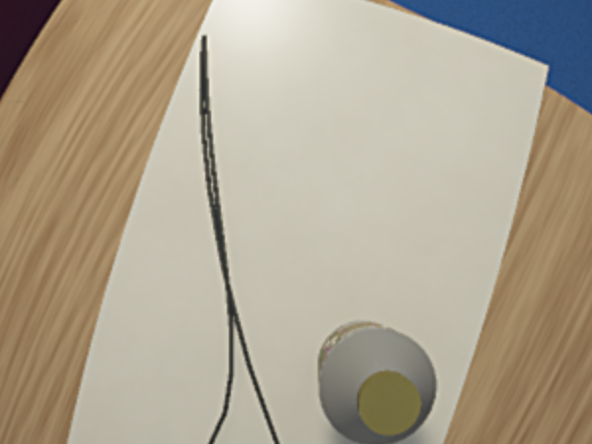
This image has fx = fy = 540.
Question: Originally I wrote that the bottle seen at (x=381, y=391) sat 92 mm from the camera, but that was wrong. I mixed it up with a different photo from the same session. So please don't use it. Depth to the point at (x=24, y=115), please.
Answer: about 433 mm

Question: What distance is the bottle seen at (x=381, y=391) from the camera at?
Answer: about 241 mm

